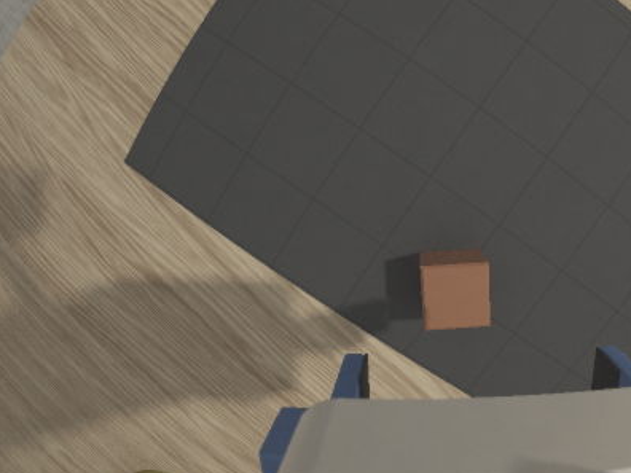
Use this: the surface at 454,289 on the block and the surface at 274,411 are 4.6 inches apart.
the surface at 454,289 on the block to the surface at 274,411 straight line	4.6 inches
